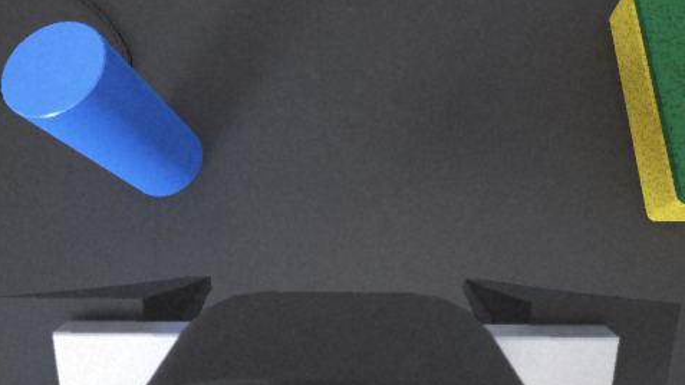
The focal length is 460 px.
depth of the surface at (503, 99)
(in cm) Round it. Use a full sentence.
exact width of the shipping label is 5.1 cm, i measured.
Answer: The surface at (503, 99) sits 24 cm from the camera.
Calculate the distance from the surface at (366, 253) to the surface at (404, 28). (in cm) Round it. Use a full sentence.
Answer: Measured in 3D, the distance from the surface at (366, 253) to the surface at (404, 28) is 13 cm.
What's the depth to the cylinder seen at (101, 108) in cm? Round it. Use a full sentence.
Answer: Along the camera's viewing axis, the cylinder seen at (101, 108) is 17 cm out.
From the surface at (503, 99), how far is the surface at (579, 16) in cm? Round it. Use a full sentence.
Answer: Going straight from the surface at (503, 99) to the surface at (579, 16) covers 7 cm.
